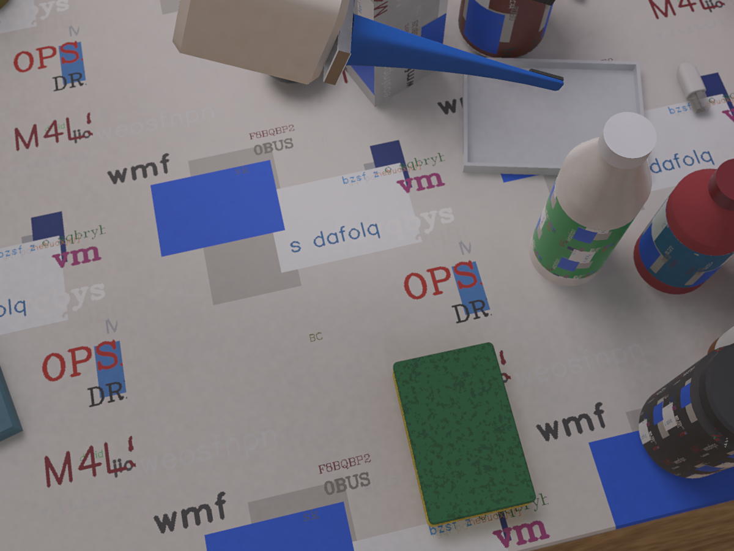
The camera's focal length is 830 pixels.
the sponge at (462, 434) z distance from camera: 556 mm
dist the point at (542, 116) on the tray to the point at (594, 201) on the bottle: 187 mm
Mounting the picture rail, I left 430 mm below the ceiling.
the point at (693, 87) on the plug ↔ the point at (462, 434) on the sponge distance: 343 mm
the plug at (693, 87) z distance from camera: 666 mm
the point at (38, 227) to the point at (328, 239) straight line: 226 mm
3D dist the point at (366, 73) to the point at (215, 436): 299 mm
